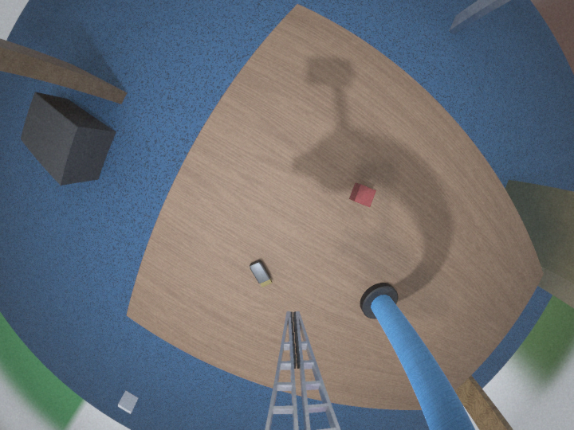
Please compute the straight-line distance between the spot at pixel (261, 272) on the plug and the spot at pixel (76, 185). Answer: 156 cm
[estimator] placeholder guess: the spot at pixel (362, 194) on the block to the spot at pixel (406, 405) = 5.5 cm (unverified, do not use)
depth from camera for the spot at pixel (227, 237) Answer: 42.2 cm
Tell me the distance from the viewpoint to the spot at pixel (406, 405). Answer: 61.2 cm
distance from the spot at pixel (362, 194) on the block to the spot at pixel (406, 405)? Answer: 94.5 cm
